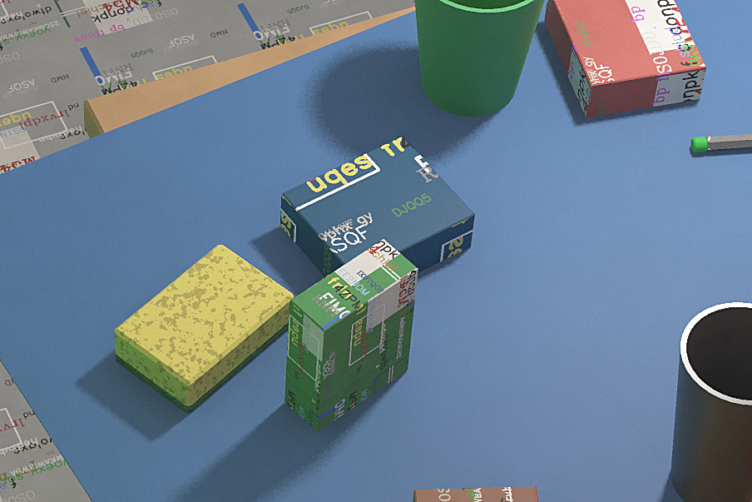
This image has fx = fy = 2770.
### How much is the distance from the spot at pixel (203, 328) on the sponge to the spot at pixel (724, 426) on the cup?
approximately 0.31 meters

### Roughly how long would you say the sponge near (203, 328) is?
approximately 0.1 meters

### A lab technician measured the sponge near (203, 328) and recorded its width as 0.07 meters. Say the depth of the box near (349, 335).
approximately 1.66 meters

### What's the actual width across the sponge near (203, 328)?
0.07 meters

